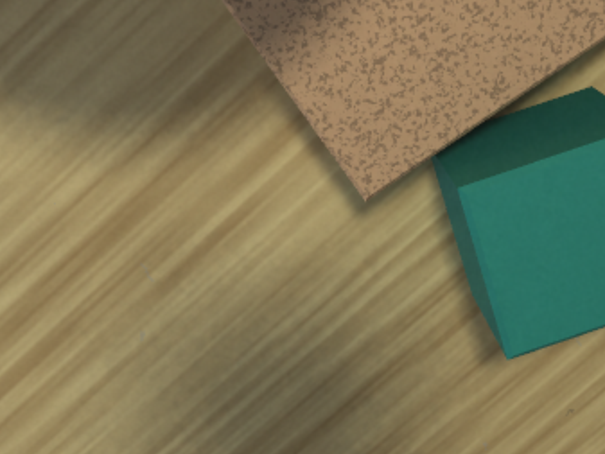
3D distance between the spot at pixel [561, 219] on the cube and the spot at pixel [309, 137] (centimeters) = 6
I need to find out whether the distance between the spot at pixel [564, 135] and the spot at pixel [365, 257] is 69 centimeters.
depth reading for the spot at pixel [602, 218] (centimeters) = 20
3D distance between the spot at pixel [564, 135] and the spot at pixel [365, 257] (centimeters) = 5
